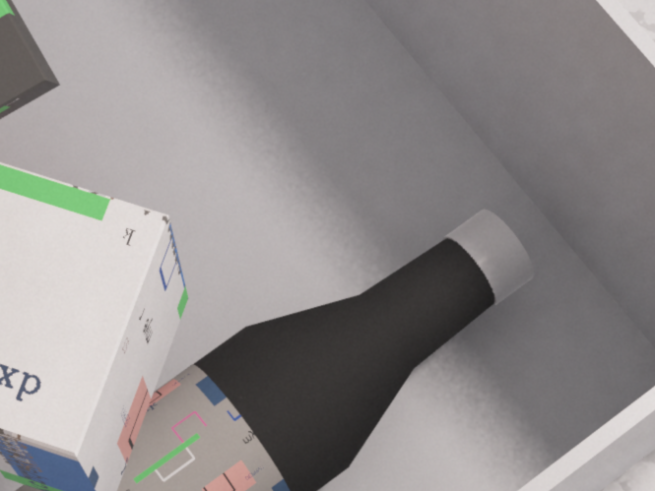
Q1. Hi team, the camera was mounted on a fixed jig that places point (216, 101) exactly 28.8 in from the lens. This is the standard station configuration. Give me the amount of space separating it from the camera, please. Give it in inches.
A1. It's 28.8 in away.

